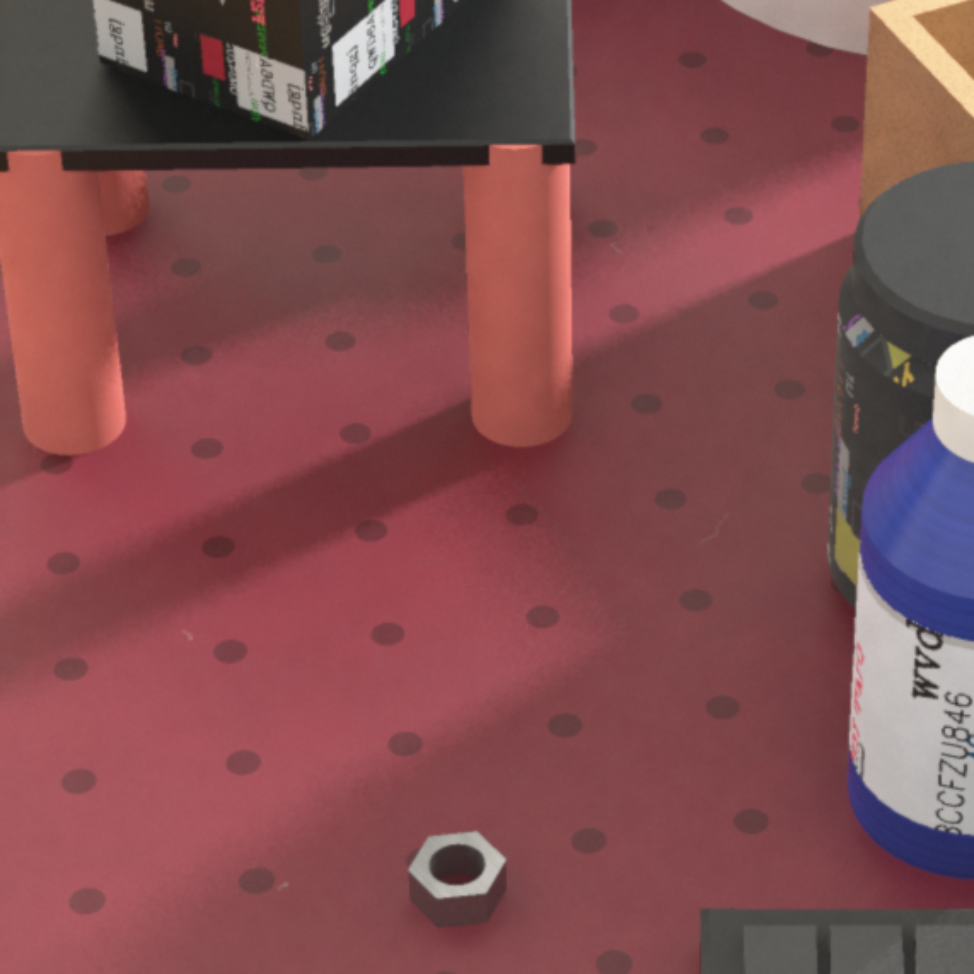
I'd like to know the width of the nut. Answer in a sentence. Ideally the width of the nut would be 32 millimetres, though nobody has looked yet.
Width-wise, the nut comes in at 22 millimetres.
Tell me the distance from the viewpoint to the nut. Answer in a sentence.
In camera coordinates, the nut has a depth of 881 millimetres.
